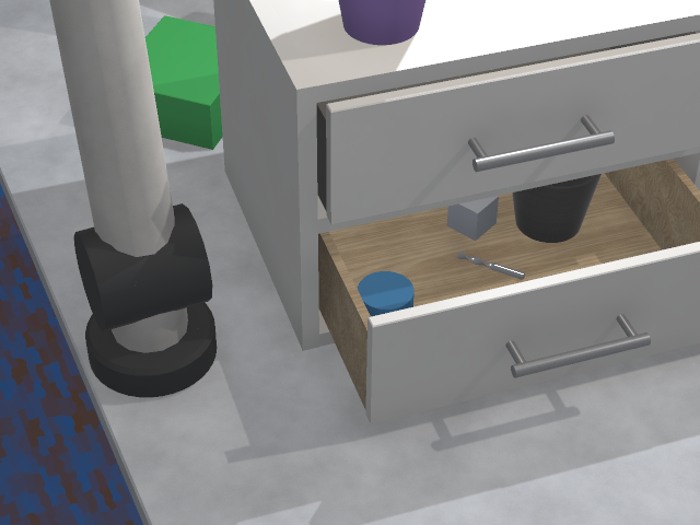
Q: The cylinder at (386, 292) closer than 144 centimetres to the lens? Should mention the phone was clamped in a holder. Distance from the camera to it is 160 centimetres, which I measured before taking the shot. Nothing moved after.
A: No
